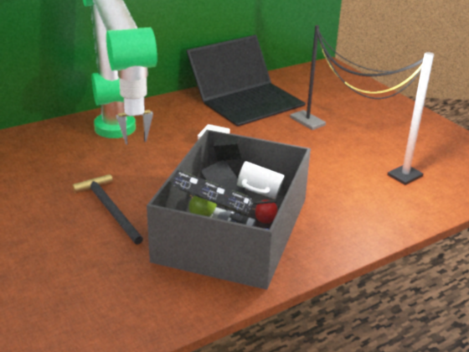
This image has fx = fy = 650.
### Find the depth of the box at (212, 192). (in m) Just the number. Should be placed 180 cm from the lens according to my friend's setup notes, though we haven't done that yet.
1.52

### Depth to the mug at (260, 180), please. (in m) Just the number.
1.69

